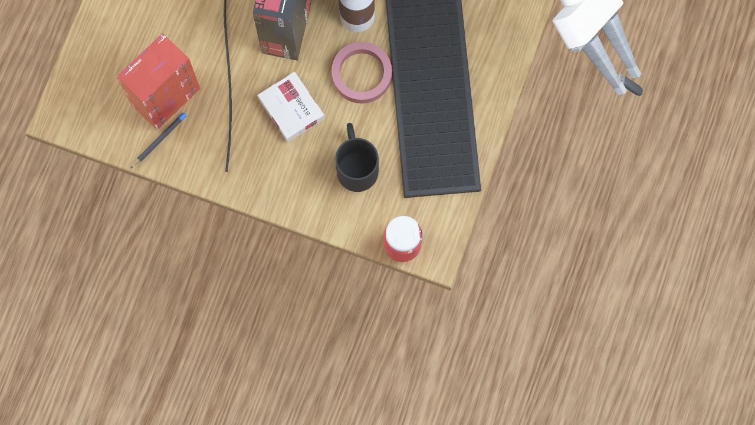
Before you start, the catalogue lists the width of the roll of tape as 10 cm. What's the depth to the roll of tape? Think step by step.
Real size = 10.0 cm (as stated)
Endpoints: (331, 72), (391, 72)
Size in pixels = 391 - 331 = 60 px
Focal length ≈ 1620 px
Distance = focal length × real size / size in pixels = 1620 × 10.0 / 60 = 270.0 cm
